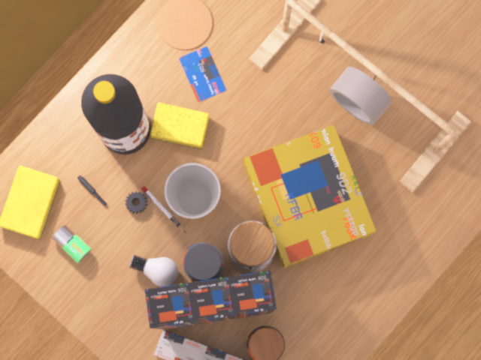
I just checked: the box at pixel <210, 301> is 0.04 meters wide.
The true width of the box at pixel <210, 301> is 0.04 meters.
